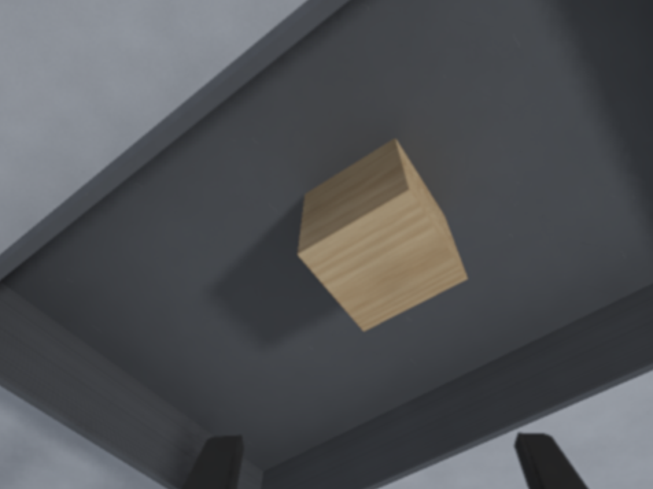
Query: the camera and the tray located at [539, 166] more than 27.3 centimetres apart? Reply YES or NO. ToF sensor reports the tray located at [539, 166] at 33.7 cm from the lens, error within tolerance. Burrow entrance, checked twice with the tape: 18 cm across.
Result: YES
